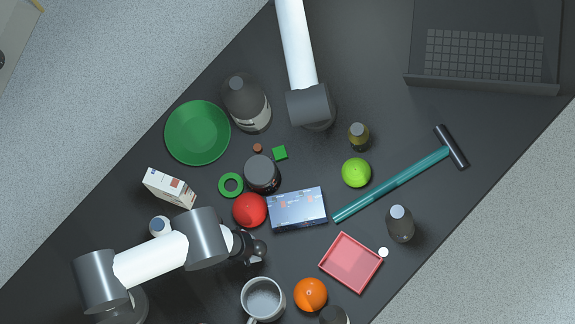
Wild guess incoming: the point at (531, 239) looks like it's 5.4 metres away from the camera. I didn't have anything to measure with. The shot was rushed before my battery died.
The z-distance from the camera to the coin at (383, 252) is 3.76 metres.
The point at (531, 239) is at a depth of 4.52 metres.
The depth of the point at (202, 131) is 3.86 metres.
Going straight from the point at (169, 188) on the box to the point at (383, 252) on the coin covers 0.5 metres.
